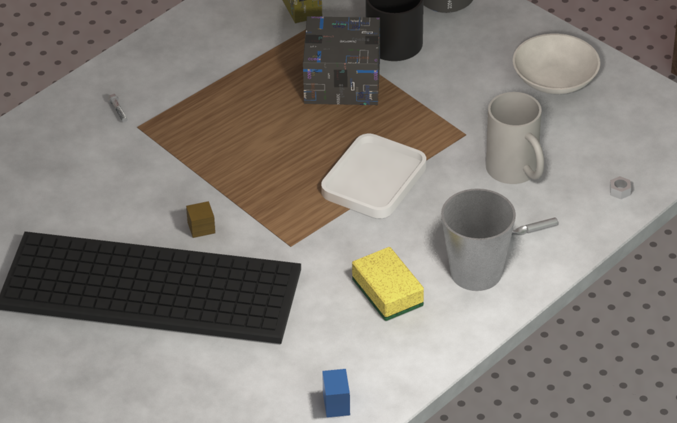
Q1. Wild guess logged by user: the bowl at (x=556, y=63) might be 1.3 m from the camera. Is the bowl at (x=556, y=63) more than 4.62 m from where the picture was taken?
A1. Nope

